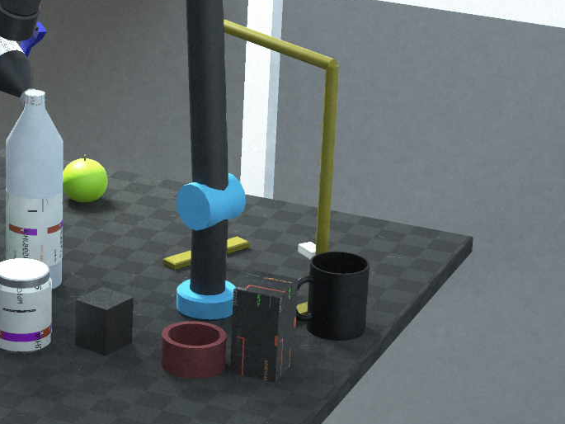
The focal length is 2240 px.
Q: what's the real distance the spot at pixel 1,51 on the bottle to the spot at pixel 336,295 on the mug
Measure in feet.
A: 2.3 ft
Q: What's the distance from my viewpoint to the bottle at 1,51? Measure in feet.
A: 11.8 ft
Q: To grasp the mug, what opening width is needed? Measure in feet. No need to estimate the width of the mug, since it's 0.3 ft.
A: 0.3 ft
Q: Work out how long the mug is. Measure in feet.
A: 0.5 ft
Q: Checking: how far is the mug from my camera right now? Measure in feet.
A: 11.6 ft
